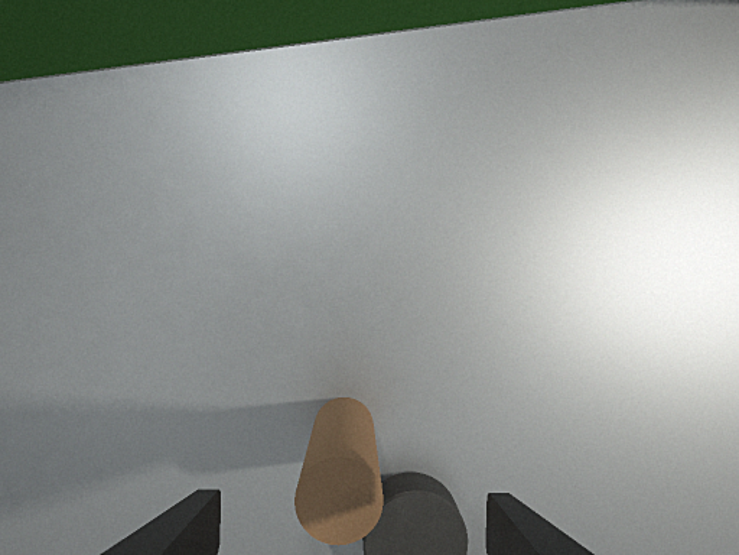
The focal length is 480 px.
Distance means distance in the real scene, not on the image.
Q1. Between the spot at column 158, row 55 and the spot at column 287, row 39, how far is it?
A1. 32 centimeters

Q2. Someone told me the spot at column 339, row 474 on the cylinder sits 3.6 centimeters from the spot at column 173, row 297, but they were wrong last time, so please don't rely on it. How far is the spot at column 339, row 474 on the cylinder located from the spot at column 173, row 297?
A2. 13.3 centimeters

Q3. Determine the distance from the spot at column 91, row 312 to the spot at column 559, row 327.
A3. 24.1 centimeters

